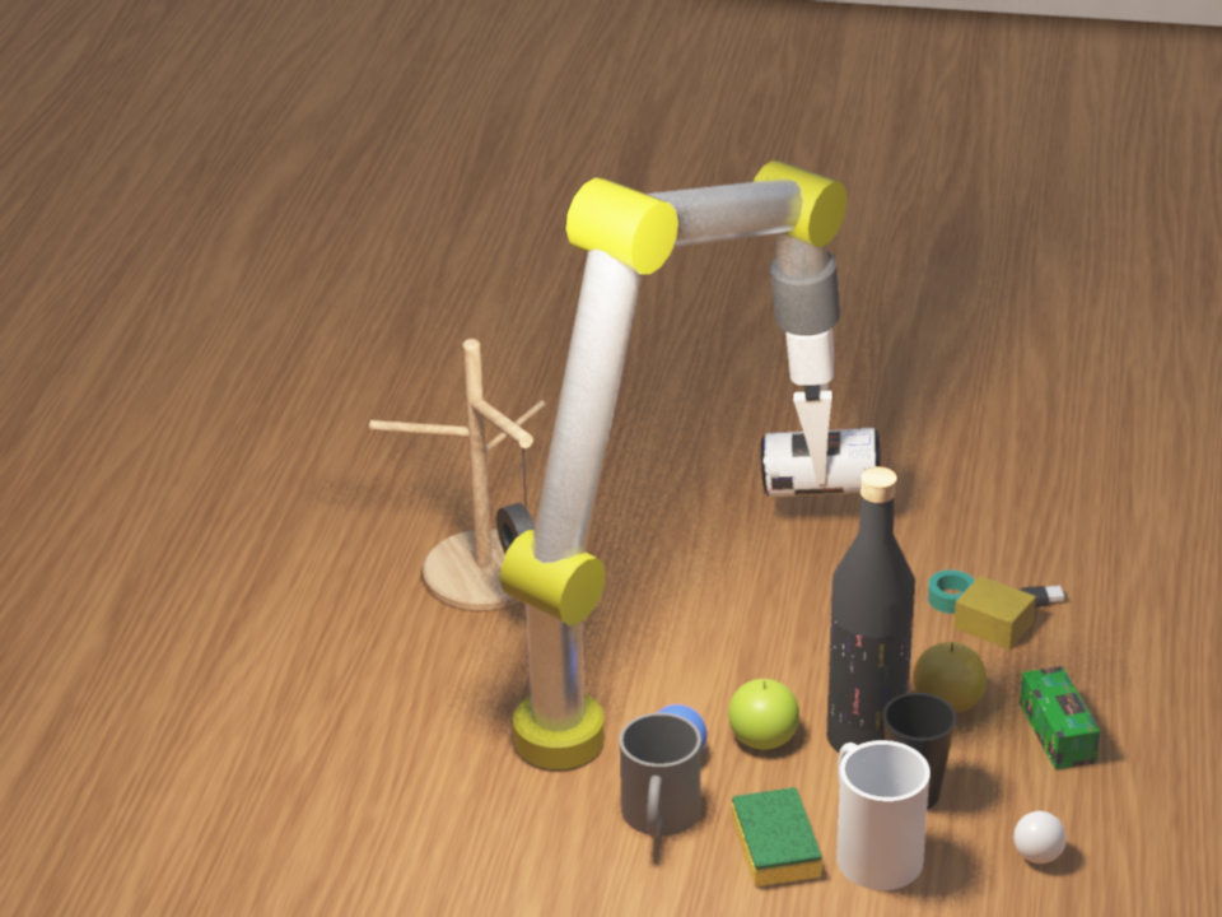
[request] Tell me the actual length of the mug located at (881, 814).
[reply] Around 0.13 m
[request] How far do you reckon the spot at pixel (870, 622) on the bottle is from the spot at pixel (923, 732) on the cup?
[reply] Around 0.13 m
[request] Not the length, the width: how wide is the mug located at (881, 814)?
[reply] Around 0.08 m
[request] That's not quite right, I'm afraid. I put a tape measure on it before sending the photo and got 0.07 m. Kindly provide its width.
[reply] 0.07 m
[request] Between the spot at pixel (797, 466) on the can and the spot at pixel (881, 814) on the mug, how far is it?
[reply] Around 0.48 m
